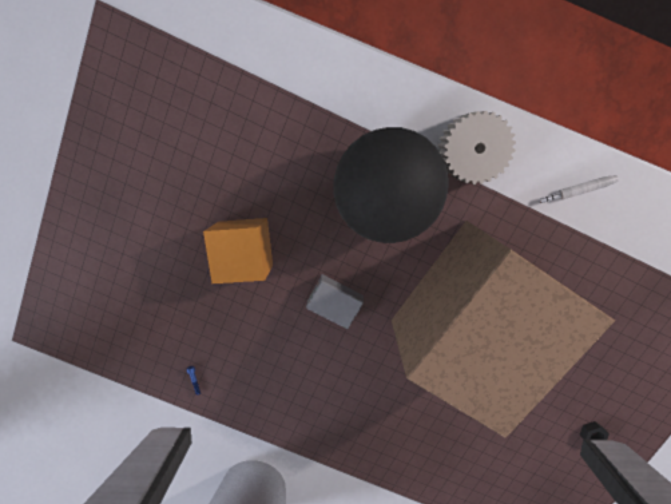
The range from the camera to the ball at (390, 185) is 22.8cm.
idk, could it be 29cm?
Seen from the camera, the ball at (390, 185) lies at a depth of 22.8cm.
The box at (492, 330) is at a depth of 22.9cm.
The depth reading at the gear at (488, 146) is 26.7cm.
